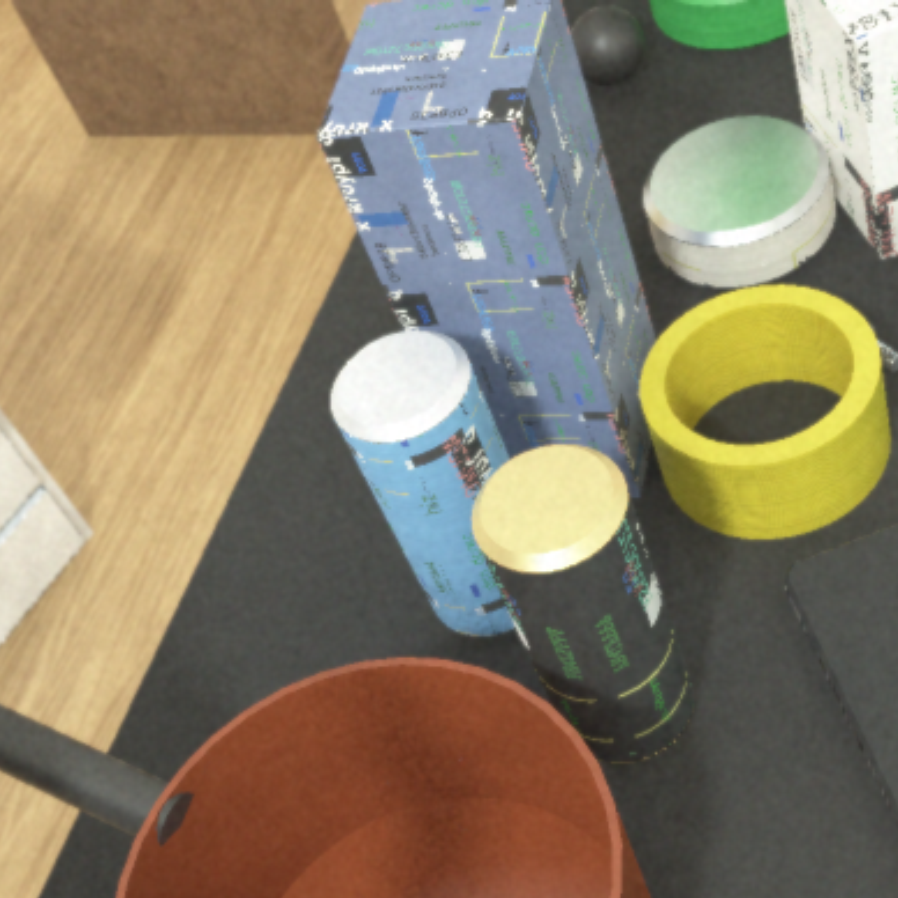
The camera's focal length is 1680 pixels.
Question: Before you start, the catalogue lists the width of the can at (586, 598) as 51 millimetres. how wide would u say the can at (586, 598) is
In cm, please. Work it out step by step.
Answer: True size ≈ 5.1 cm (given)
There's nothing to calculate: the width is 5.1 cm.
